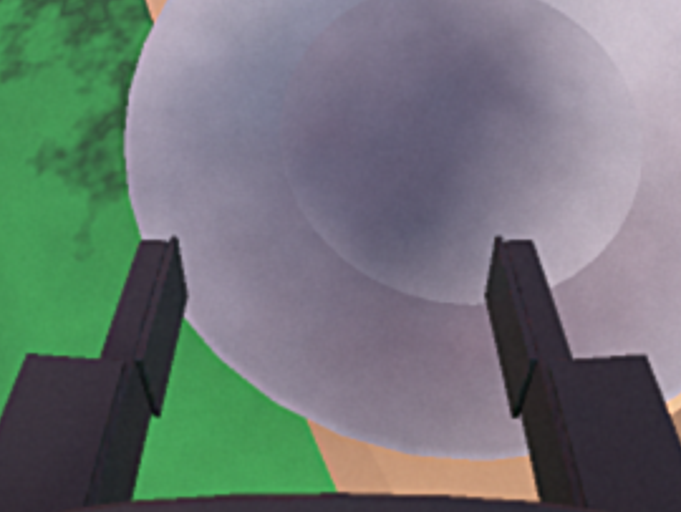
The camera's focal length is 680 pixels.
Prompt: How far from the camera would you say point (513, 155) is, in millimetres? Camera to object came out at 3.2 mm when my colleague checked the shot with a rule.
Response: That 3.2 mm doesn't fit this picture. I'd estimate 207 mm.

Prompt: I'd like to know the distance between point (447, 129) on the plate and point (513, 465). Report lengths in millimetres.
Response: 104 mm

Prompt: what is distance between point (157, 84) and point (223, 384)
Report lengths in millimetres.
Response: 94 mm

